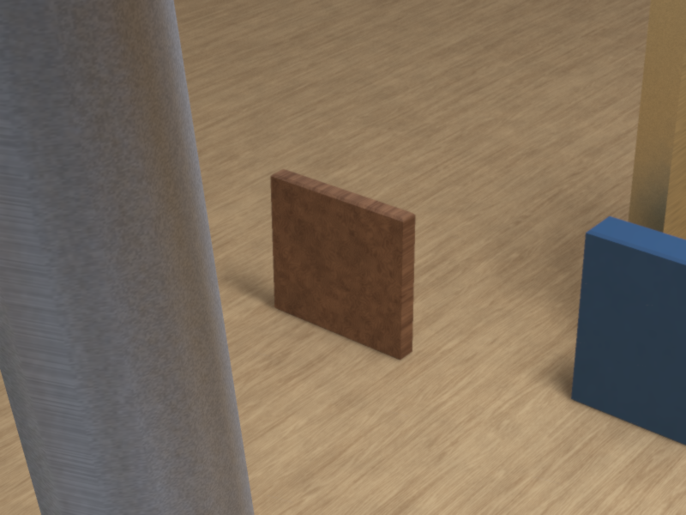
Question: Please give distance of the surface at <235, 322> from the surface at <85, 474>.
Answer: 1.989 m.

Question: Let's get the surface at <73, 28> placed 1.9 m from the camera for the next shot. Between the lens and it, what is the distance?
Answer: 0.264 m.

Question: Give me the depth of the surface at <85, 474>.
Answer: 0.329 m.

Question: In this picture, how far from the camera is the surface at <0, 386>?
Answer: 2.146 m.

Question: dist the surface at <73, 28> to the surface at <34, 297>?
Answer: 0.064 m.

